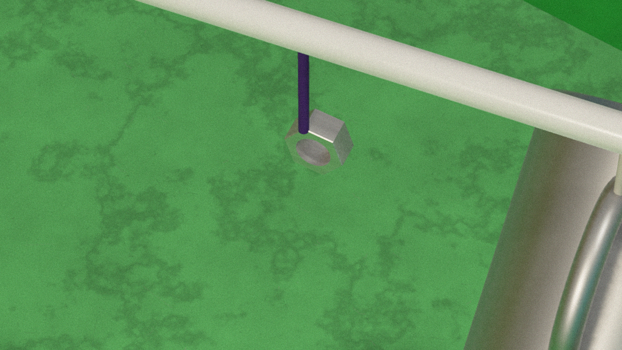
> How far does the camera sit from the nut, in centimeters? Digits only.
75.1
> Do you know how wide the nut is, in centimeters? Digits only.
2.2
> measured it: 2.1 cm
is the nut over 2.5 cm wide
no
